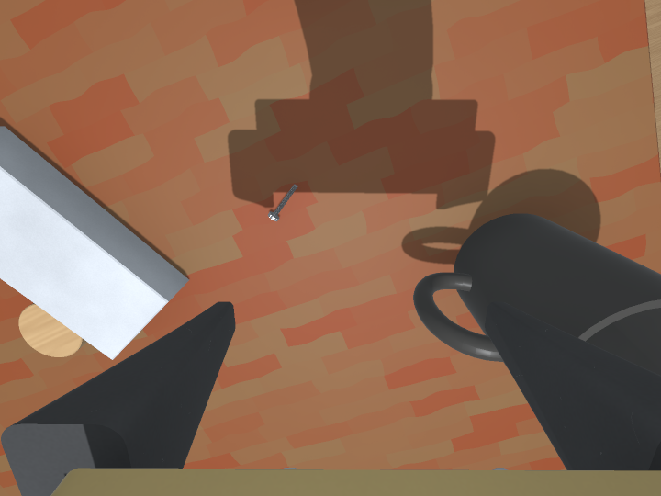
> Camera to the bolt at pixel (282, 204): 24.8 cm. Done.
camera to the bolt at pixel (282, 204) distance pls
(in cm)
The range from the camera to the bolt at pixel (282, 204) is 24.8 cm.
